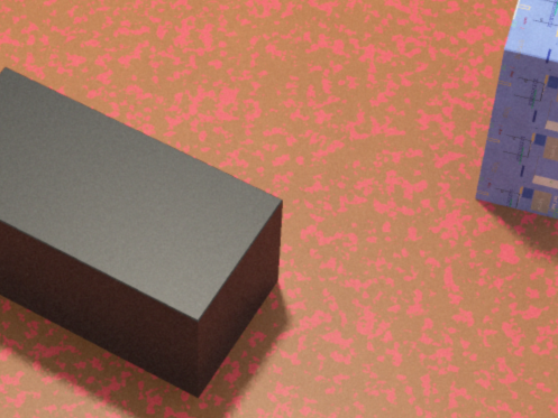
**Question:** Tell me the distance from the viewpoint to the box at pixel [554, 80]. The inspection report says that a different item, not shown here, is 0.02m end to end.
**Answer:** 1.28m from the camera.

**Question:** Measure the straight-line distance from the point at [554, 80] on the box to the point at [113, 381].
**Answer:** roughly 0.34m

